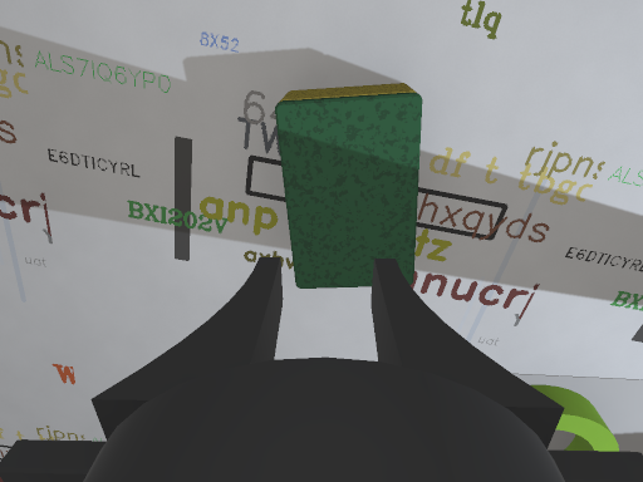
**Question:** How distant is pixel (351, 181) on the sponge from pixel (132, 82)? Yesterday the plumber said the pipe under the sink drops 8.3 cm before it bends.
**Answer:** About 12 cm.

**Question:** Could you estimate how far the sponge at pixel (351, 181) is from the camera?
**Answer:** About 17 cm.

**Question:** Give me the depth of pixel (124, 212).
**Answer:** About 23 cm.

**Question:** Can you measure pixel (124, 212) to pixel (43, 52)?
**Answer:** About 9 cm.

